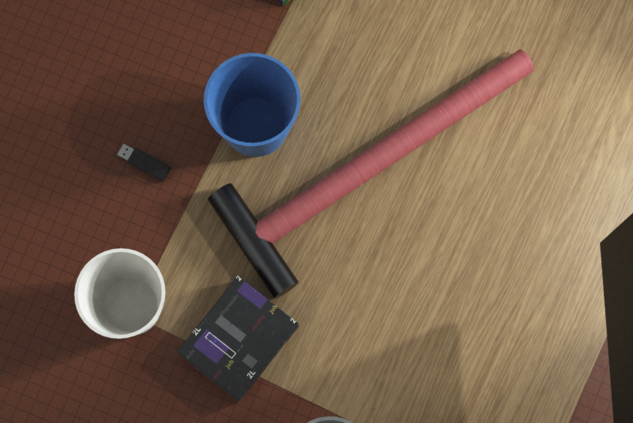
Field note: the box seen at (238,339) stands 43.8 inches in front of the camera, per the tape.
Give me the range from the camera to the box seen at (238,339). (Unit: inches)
43.8 inches
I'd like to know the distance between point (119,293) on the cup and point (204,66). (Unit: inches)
about 8.1 inches
